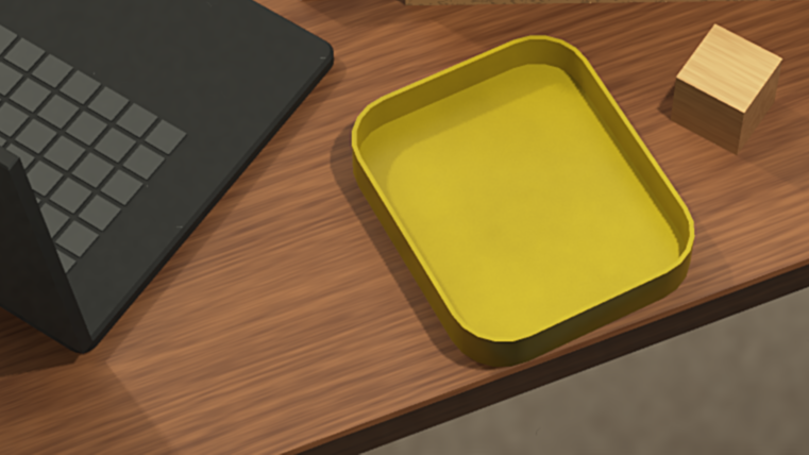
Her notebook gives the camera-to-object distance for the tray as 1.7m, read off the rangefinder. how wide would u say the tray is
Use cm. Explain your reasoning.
Depth = 170.0 cm (given)
Edge pixels: (407, 267), (633, 130)
Size in pixels = sqrt((633 - 407)^2 + (267 - 130)^2) = 264 px
Focal length: about 2900 px
Real size = depth * size in pixels / focal length = 170.0 * 264 / 2900 = 15.5 cm
